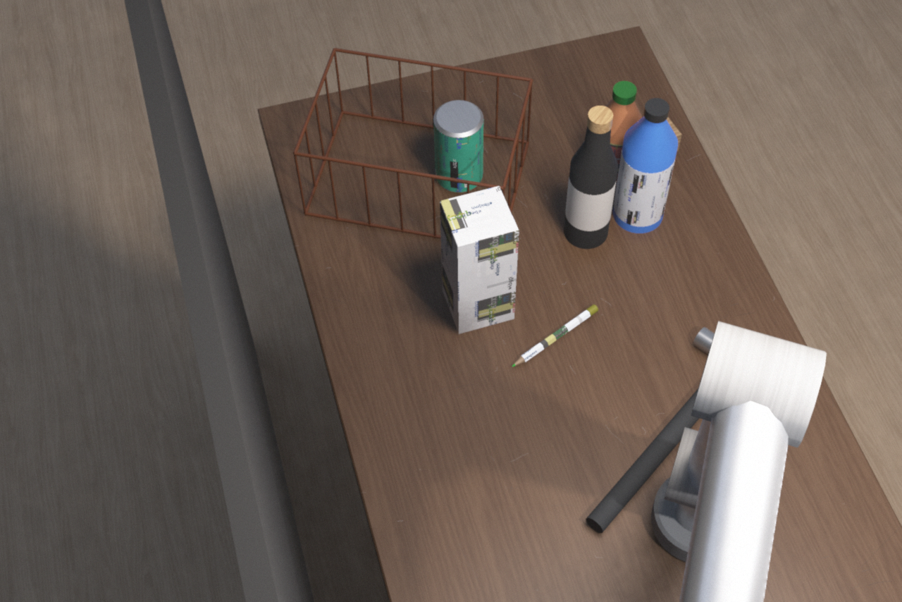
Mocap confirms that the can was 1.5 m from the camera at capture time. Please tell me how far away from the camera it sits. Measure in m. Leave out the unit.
1.5
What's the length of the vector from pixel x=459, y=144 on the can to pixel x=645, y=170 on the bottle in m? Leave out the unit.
0.2
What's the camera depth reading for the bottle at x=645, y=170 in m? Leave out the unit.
1.4
